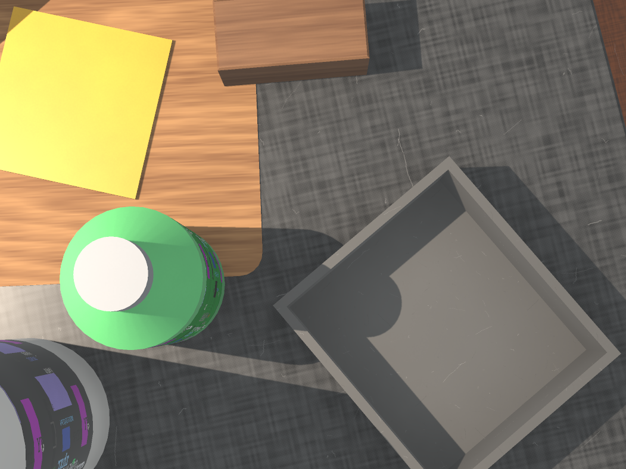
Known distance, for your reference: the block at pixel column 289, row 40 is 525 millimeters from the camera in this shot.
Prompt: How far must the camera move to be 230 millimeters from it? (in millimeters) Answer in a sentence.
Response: It works out to 295 millimeters.

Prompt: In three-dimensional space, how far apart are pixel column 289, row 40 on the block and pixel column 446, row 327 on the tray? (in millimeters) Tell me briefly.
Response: Straight line: 172 millimeters.

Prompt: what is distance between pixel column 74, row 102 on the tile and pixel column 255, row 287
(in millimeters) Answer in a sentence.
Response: I get 141 millimeters.

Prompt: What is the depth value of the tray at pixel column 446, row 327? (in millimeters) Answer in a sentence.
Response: The camera is 549 millimeters from the tray at pixel column 446, row 327.

